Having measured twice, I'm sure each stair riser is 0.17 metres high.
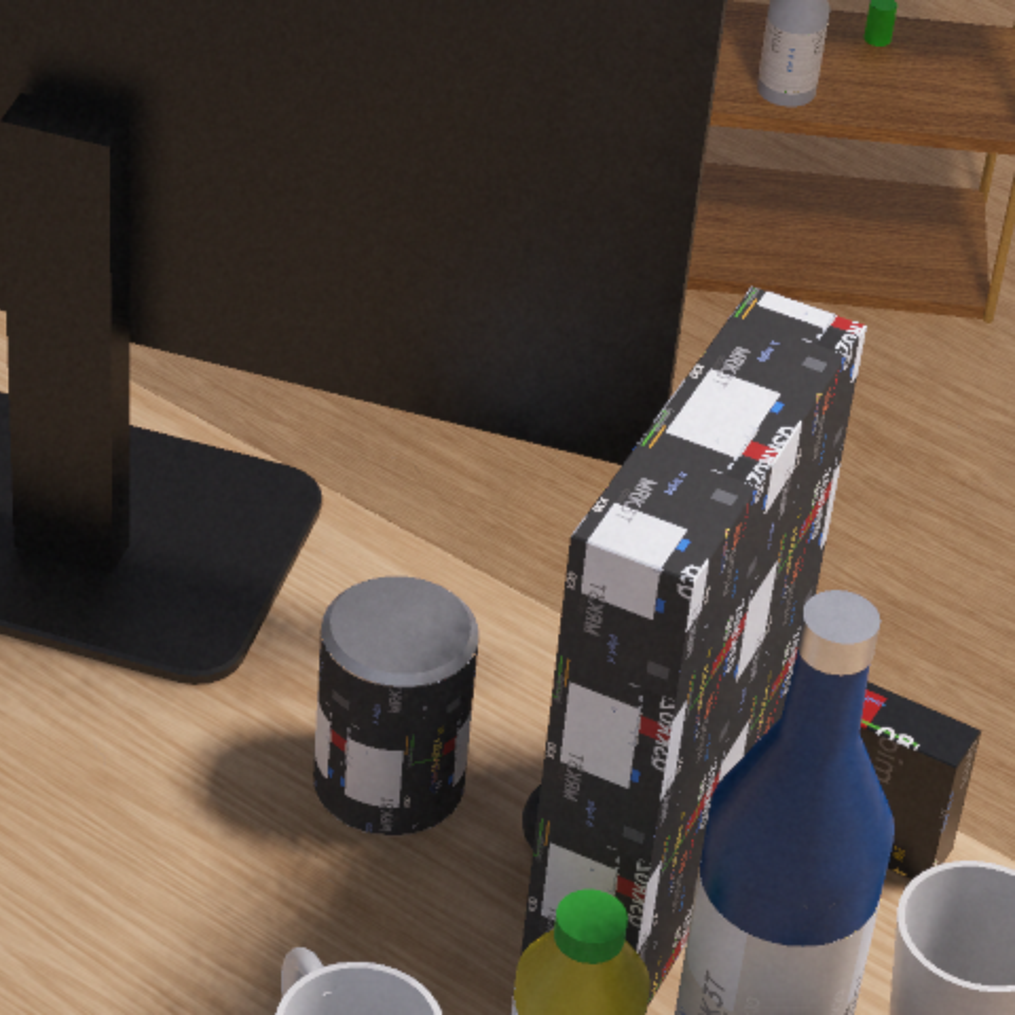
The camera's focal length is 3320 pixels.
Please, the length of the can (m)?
0.12 metres

